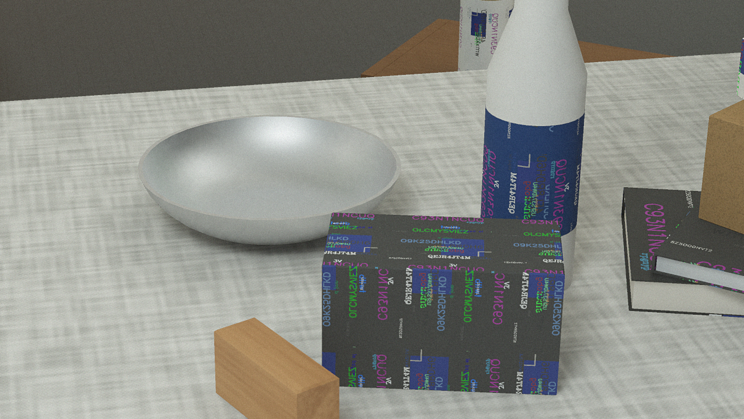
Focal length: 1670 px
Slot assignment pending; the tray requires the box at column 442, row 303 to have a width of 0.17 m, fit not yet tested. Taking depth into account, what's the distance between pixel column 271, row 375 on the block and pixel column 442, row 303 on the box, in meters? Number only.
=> 0.106
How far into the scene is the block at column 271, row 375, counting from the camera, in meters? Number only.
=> 0.87
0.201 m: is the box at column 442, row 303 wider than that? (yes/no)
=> No.
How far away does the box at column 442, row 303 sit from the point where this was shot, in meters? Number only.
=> 0.91
